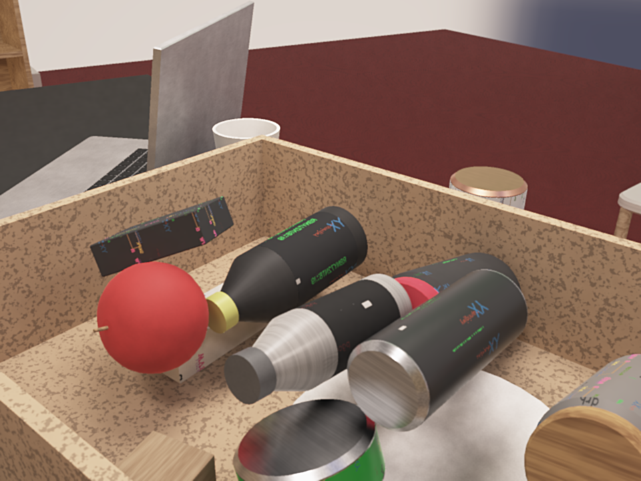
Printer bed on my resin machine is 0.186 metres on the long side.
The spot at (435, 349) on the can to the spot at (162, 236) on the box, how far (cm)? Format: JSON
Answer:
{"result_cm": 22.3}
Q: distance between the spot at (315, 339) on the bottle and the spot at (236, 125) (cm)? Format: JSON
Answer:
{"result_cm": 46.3}
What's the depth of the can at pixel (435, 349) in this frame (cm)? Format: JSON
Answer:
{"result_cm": 35}
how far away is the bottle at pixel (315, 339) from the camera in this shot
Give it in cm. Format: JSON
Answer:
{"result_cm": 38.6}
